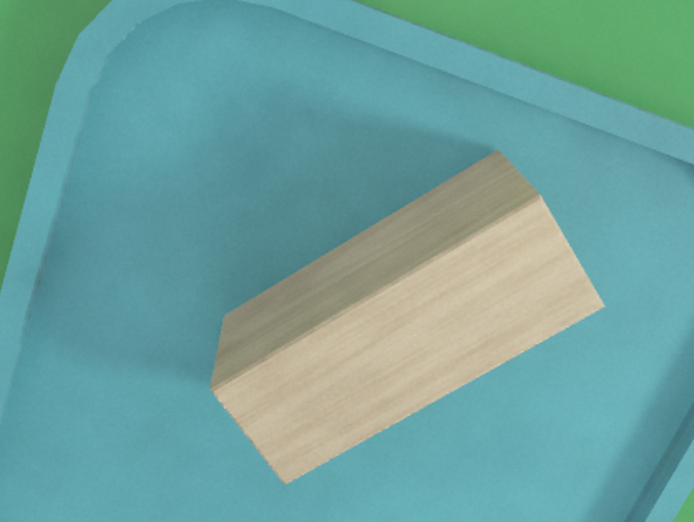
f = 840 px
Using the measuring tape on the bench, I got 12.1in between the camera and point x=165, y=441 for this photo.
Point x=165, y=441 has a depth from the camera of 12.1in.
